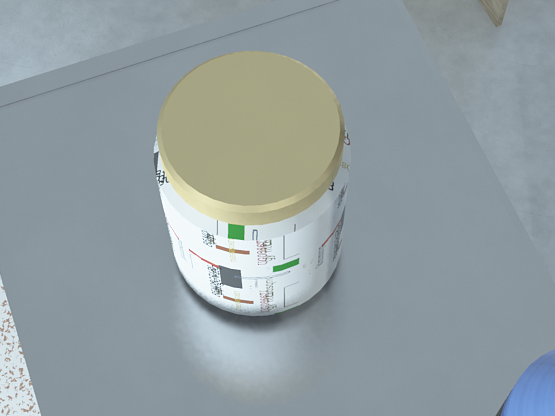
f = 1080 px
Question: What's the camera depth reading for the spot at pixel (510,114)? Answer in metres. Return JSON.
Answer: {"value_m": 2.322}

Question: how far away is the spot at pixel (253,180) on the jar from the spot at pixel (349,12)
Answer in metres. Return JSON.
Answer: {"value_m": 0.198}

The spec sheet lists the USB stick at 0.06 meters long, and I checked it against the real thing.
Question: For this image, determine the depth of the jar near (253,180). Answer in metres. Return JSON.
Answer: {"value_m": 0.41}

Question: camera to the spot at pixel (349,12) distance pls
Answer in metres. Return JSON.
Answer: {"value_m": 0.578}

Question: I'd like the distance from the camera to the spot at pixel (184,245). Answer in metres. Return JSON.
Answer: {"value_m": 0.456}

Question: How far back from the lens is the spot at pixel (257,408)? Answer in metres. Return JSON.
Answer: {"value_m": 0.481}

